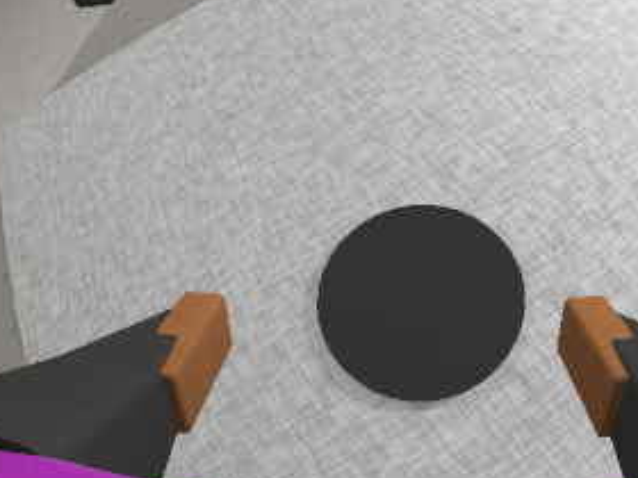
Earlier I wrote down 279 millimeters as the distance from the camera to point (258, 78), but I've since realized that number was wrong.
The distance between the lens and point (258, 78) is 287 millimeters.
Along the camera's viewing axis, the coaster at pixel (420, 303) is 204 millimeters out.
